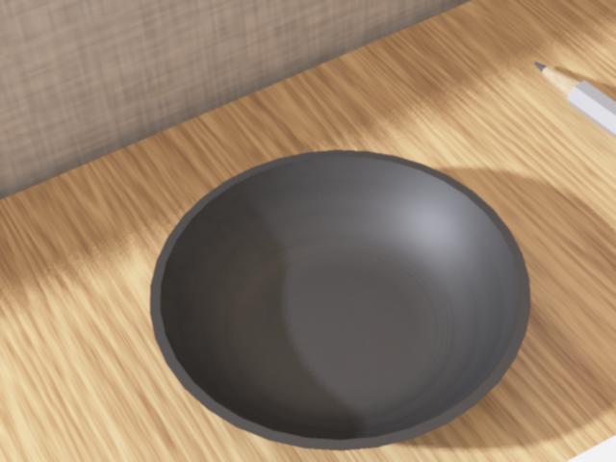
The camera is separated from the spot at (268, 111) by 38 cm.
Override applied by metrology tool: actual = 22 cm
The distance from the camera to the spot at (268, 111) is 22 cm.
